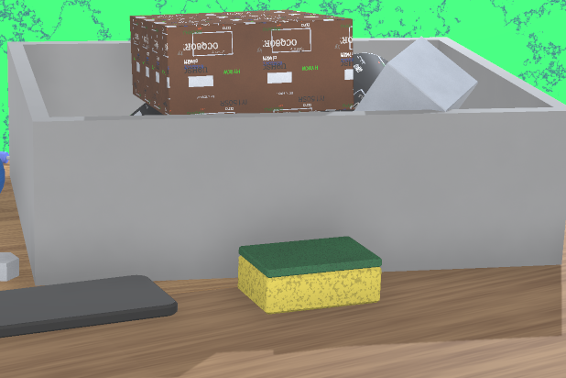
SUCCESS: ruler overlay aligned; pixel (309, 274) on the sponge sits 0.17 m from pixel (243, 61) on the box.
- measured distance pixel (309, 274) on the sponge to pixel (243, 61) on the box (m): 0.17
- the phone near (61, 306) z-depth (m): 1.047
